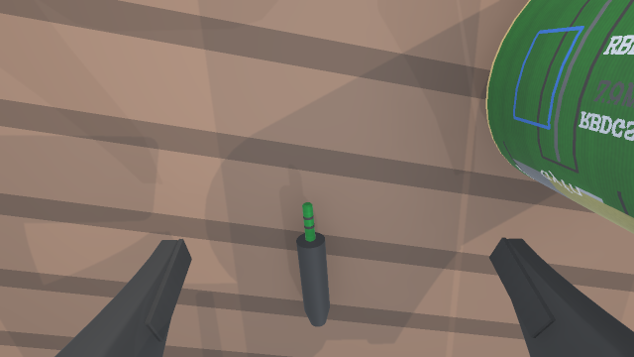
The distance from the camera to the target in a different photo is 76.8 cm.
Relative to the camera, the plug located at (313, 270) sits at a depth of 10.4 cm.
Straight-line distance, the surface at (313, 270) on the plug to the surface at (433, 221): 4.7 cm.
